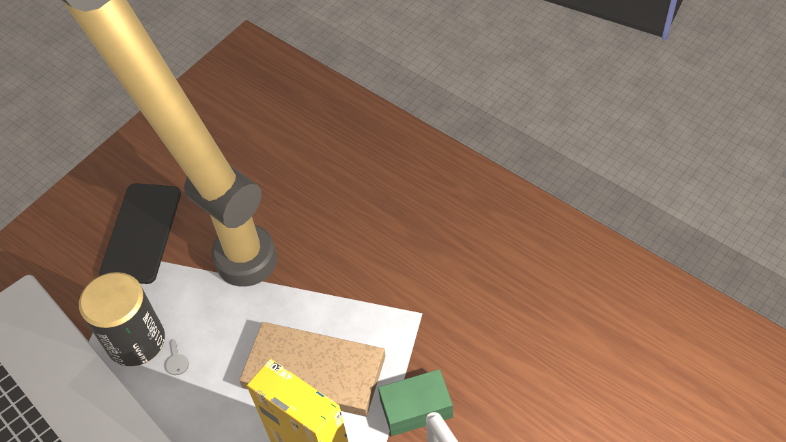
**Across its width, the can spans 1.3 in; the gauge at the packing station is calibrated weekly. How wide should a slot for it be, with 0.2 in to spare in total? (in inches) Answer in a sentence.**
It works out to 1.5 in.

